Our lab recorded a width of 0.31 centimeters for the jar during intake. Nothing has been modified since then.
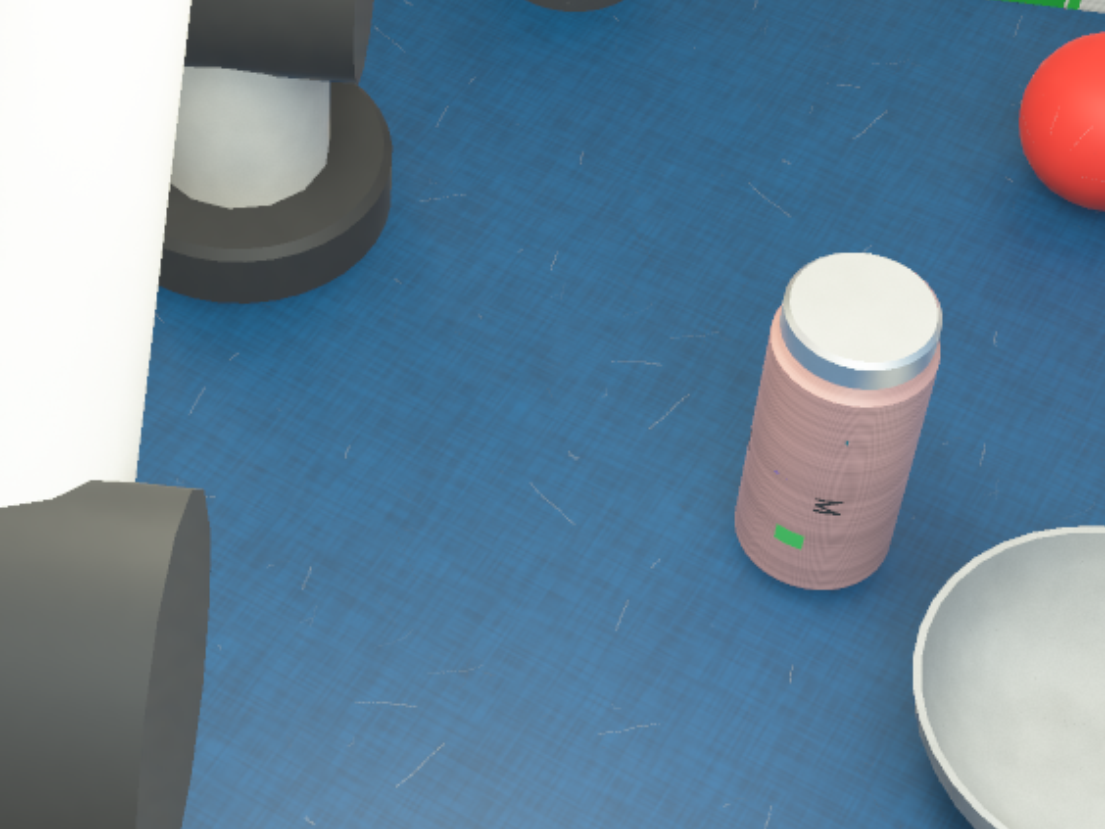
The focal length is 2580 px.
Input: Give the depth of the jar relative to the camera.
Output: Looks like 95.4 centimeters.
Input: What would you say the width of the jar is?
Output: I think there's been a mix-up: it looks like 6.2 centimeters, not 0.31 centimeters.
